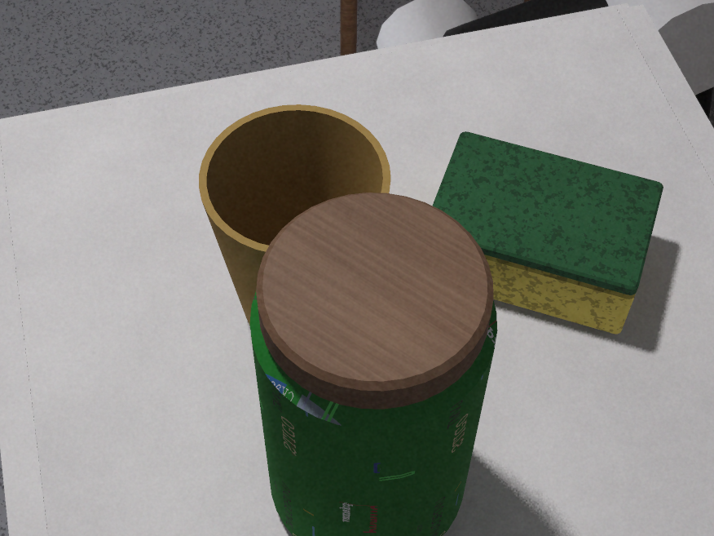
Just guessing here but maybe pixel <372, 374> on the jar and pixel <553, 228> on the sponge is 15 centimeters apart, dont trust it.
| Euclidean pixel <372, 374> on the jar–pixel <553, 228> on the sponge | 18 centimeters. |
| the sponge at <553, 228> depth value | 49 centimeters. |
